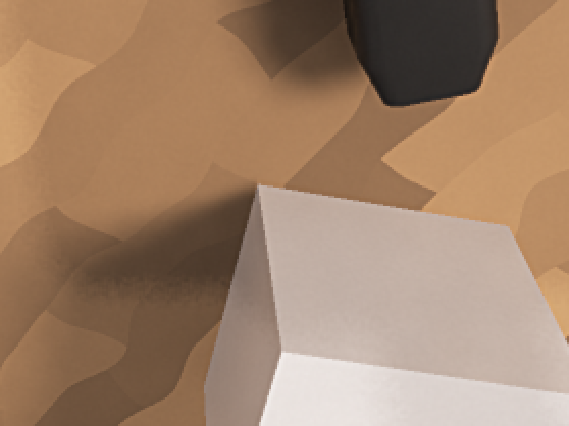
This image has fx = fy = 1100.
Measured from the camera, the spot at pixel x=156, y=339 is 15 cm away.
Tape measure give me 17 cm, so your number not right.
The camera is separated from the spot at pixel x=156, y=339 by 17 cm.
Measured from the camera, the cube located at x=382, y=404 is 13 cm away.
